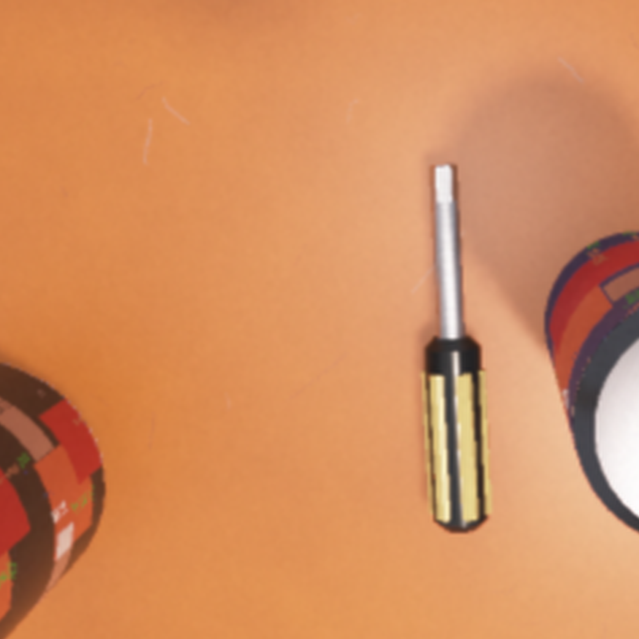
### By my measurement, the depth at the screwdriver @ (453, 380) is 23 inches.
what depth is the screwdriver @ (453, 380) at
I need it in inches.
23 inches, as you mentioned.

